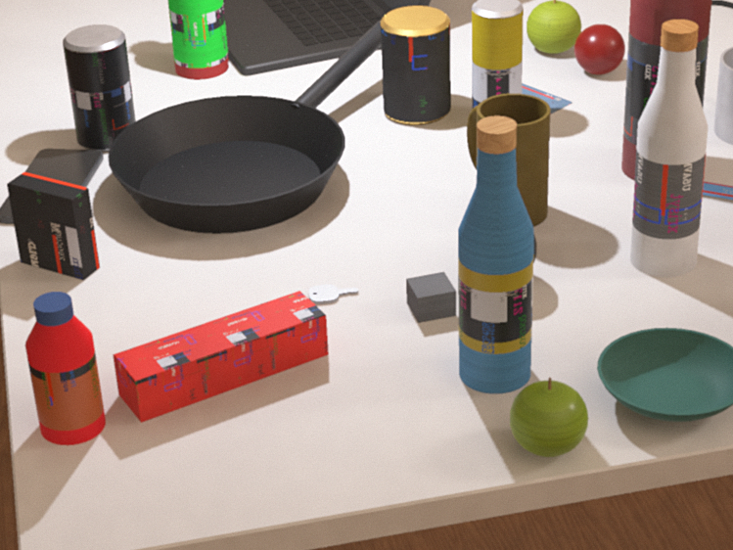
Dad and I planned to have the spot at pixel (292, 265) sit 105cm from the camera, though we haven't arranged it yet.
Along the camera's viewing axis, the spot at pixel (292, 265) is 152cm out.
